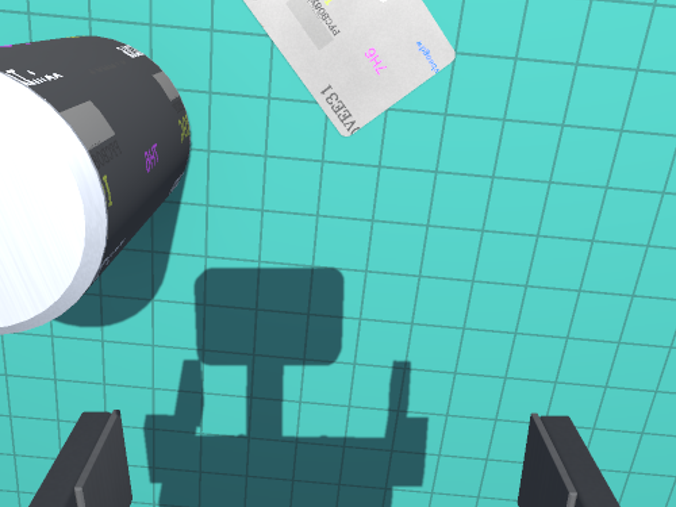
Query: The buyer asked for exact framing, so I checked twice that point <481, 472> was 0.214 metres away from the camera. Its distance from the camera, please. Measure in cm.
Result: 21.4cm
